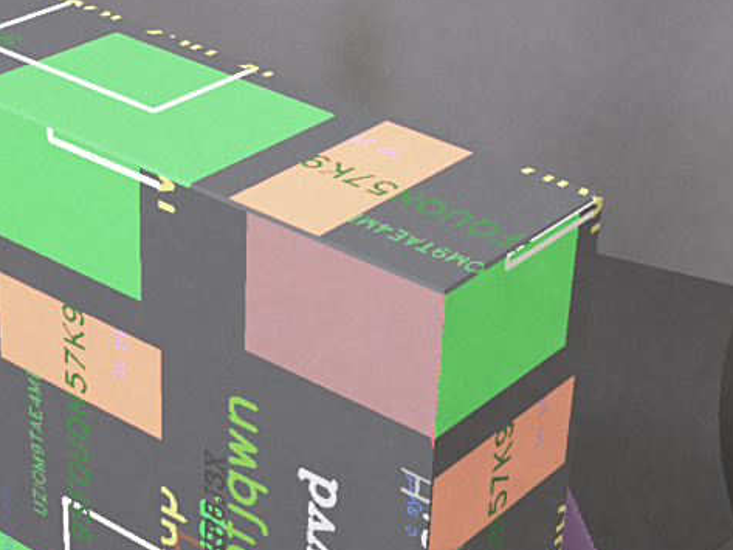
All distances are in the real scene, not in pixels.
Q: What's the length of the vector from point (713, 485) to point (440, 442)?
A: approximately 515 mm
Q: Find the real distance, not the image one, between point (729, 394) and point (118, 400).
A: approximately 349 mm
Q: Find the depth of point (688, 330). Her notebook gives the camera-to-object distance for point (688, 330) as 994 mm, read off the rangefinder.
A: 994 mm
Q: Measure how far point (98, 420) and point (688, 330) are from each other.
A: approximately 596 mm
